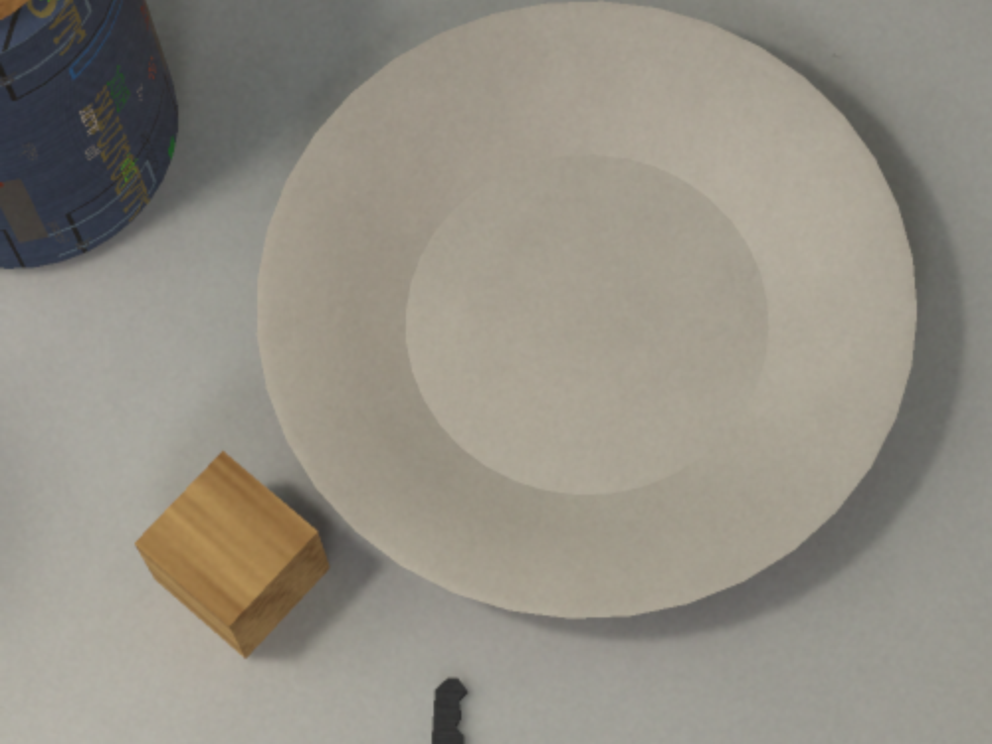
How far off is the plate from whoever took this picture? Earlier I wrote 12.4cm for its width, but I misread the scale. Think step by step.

Real span ~ 16.1 cm
Endpoints: (258, 310), (915, 310)
Span in the image = 915 - 258 = 657 px
Focal length ~ 2780 px
Depth = focal length * real span / span in the image = 2780 * 16.1 / 657 = 68.1 cm
